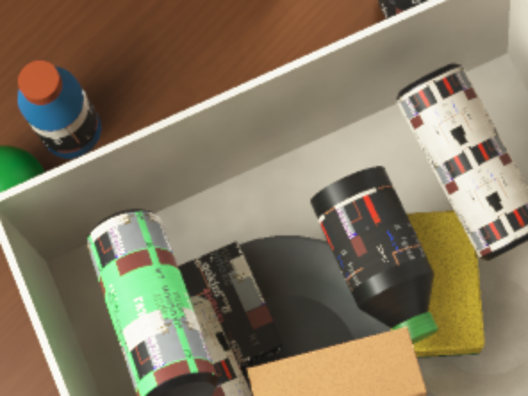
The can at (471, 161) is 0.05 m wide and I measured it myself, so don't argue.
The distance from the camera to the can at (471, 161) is 1.22 m.
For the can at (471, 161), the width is 0.05 m.
